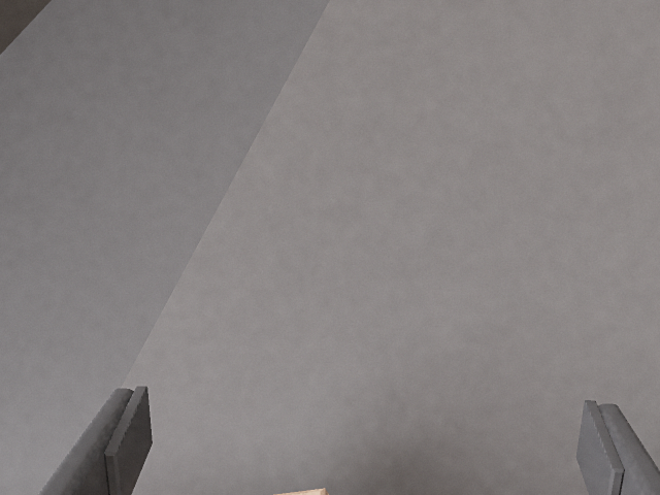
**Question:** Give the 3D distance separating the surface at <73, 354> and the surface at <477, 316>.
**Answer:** 116 millimetres.

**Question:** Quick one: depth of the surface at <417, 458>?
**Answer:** 204 millimetres.

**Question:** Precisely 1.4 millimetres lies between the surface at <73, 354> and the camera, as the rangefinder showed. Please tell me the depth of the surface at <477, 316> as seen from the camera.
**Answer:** 224 millimetres.

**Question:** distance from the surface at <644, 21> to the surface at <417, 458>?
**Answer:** 167 millimetres.

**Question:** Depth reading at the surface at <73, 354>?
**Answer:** About 248 millimetres, going by the photo. Is 1.4 millimetres a typo?

